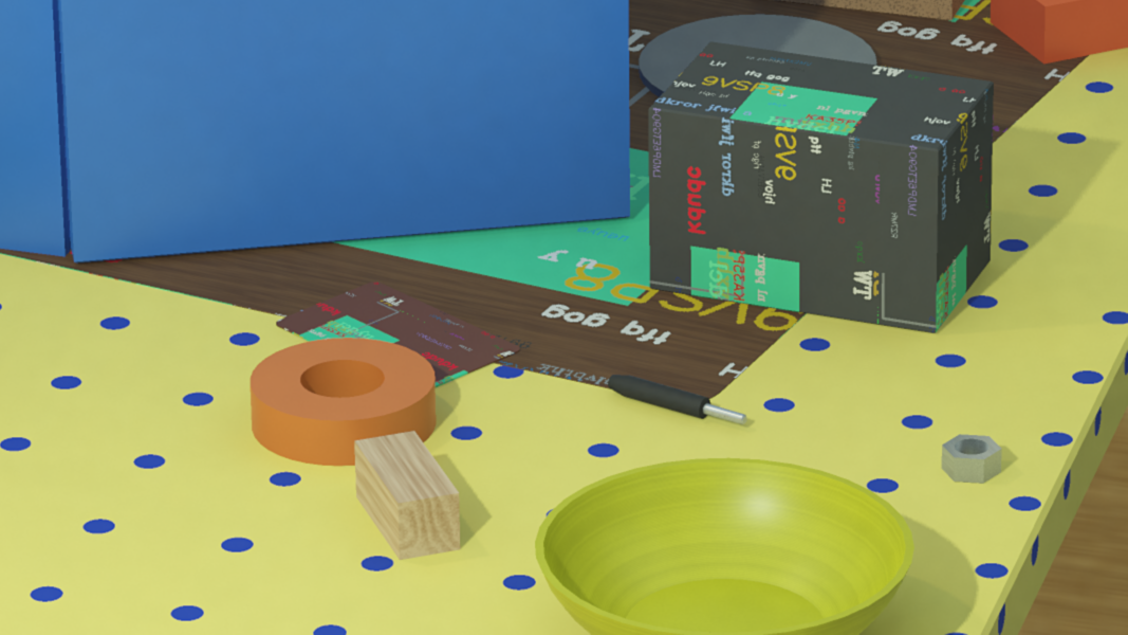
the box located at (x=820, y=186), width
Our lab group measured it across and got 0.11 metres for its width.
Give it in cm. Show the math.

Actual size ≈ 11.0 cm (as stated)
So the width is 11.0 cm.
